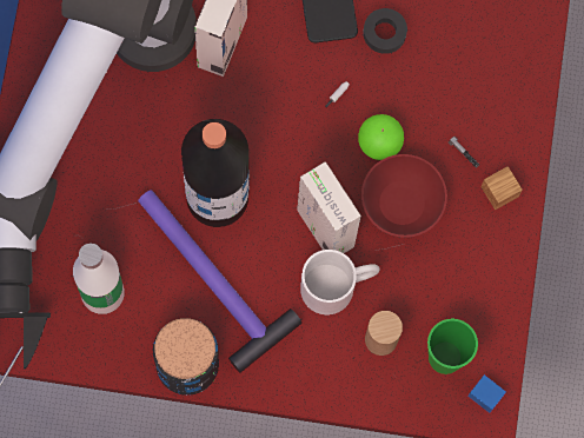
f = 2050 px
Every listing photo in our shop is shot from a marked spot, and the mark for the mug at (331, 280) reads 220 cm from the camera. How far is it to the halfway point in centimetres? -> 110 cm
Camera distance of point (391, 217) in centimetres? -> 222 cm
